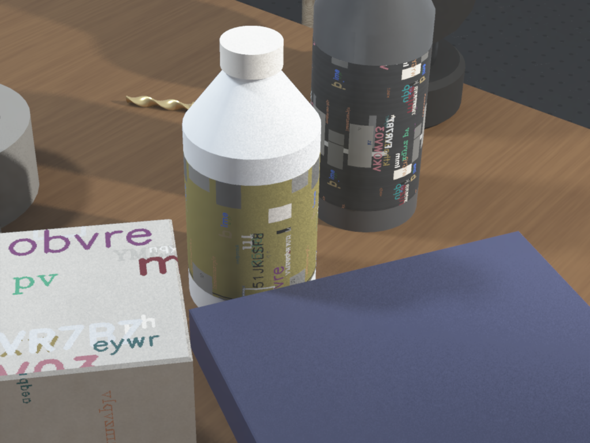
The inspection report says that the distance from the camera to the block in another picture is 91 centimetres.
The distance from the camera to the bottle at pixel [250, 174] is 55 centimetres.
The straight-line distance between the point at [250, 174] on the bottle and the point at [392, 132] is 12 centimetres.
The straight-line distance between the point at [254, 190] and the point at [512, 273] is 15 centimetres.
